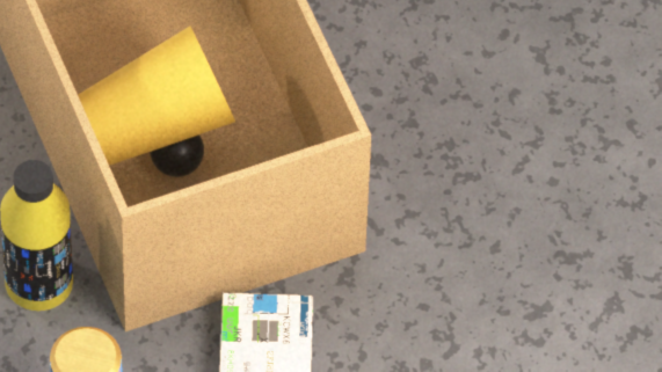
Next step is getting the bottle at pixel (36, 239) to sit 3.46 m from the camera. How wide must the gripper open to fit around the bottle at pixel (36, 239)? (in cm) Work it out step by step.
Distance: about 377.9 cm
Opposite edges: (2, 236), (69, 233)
Span in the image = sqrt((69 - 2)^2 + (236 - 233)^2) = 67 px
Focal length: about 4980 px
Real span = distance * span in the image / focal length = 377.9 * 67 / 4980 = 5.1 cm
